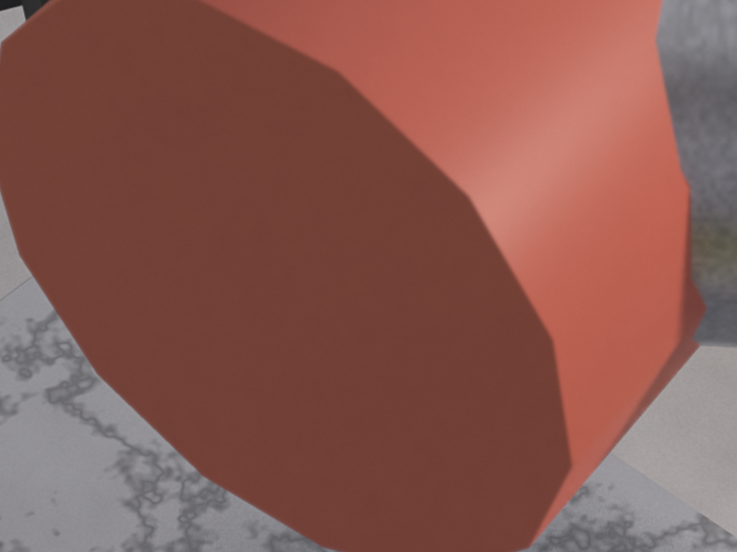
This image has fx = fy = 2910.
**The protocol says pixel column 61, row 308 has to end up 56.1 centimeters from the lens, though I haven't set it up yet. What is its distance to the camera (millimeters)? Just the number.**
441

